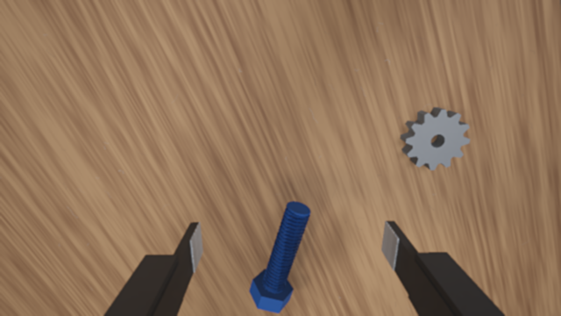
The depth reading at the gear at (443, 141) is 7.9 inches.
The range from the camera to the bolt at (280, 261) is 8.7 inches.
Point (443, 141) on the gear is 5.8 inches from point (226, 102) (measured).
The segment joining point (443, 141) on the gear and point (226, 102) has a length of 5.8 inches.
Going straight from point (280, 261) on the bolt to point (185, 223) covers 3.2 inches.
